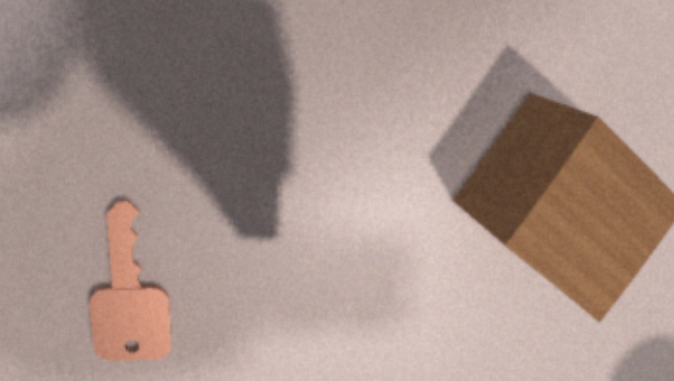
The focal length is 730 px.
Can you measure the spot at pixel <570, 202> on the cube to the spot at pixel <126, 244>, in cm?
10.8
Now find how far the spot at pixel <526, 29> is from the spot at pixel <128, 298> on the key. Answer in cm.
12.6
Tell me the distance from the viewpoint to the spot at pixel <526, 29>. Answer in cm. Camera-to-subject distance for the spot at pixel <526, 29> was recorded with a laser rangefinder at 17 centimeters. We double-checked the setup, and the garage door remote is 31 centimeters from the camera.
17
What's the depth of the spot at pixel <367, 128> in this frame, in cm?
16.9
